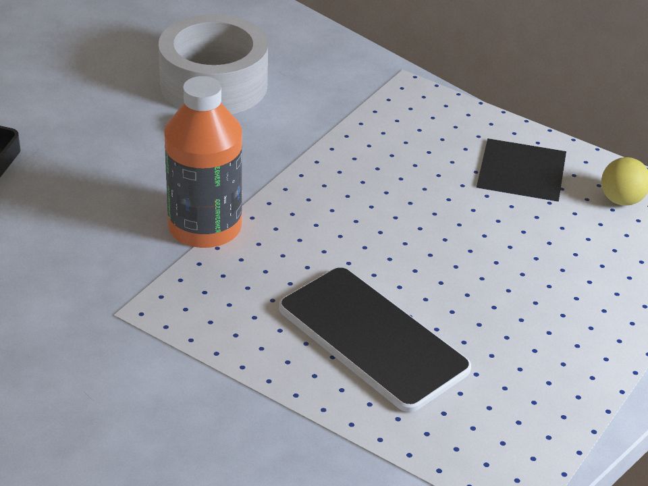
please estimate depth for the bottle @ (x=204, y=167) Somewhere near 1103 millimeters.
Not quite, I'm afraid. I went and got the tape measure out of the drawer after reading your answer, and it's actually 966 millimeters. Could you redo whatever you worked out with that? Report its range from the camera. The depth is 966 millimeters.
